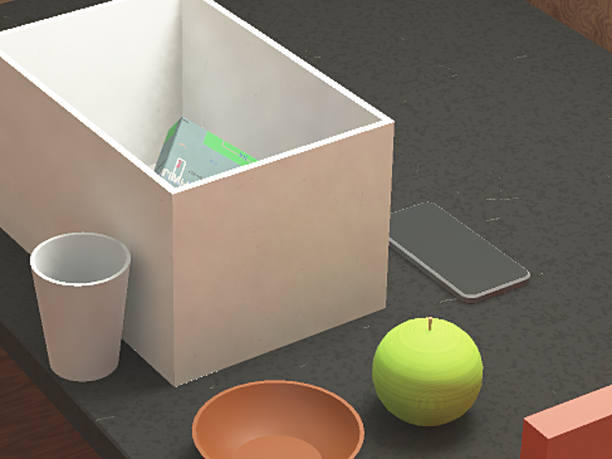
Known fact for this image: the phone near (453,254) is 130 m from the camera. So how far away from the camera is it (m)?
I think there's been a mix-up: it looks like 1.85 m, not 130 m.
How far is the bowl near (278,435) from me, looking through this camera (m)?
1.64 m
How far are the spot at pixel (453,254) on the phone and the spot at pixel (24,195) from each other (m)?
0.36 m
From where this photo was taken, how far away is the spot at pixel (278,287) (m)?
1.71 m
